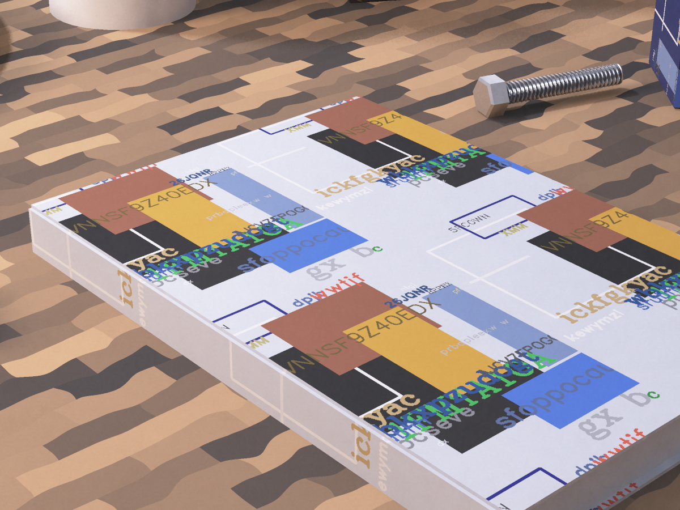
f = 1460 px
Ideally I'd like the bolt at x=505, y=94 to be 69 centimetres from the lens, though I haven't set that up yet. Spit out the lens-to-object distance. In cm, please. 50
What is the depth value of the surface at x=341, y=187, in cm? 42
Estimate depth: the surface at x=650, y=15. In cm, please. 60
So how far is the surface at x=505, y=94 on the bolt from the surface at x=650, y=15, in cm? 13
